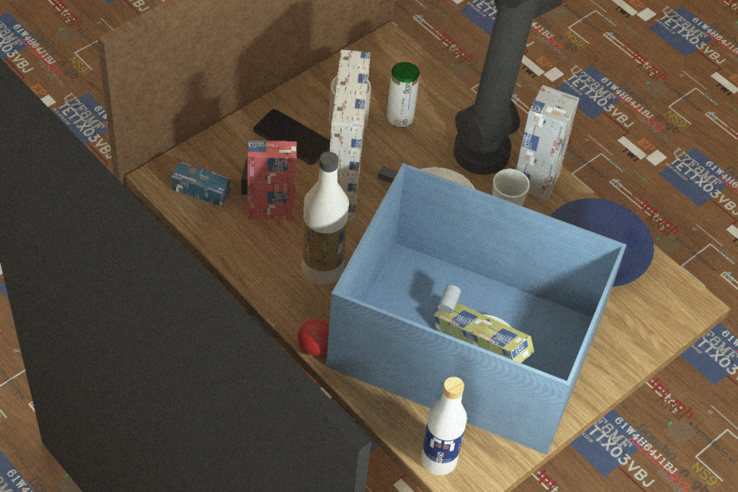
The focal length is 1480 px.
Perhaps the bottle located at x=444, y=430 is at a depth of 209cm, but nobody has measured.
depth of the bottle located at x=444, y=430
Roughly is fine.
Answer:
230cm.
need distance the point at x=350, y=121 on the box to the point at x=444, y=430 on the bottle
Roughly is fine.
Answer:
56cm.
